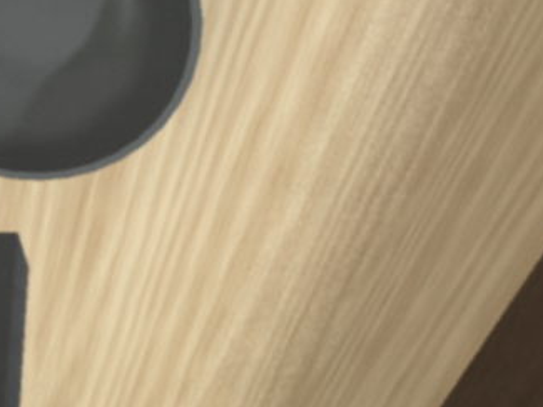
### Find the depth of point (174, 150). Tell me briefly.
Depth: 25 cm.

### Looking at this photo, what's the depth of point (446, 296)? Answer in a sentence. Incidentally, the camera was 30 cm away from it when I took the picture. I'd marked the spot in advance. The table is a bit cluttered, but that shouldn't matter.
The camera is 30 cm from point (446, 296).

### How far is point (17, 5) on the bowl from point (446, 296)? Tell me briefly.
Straight line: 20 cm.

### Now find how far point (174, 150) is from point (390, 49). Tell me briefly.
8.1 cm

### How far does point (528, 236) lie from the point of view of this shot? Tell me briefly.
Depth: 28.6 cm.

